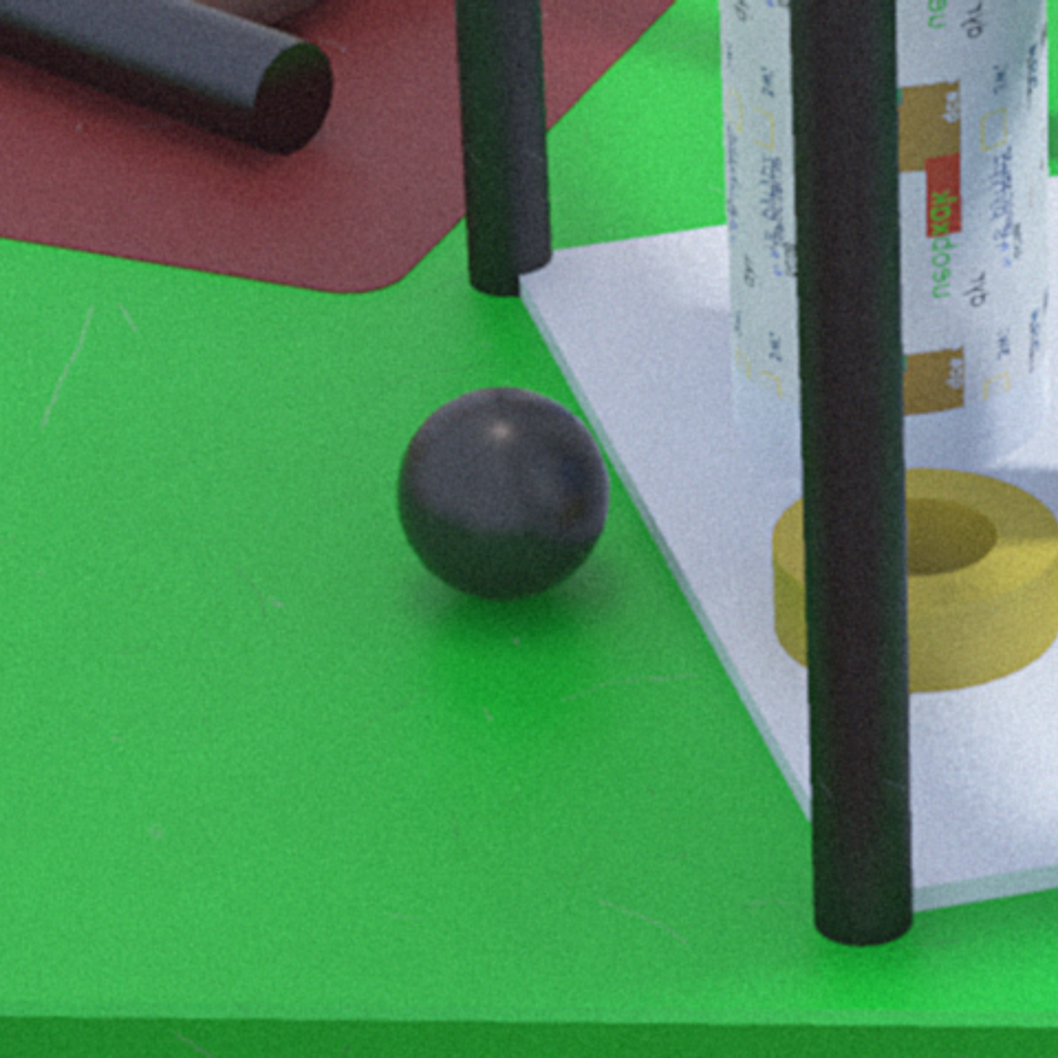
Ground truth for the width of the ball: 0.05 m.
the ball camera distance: 1.63 m.
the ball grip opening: 0.05 m.
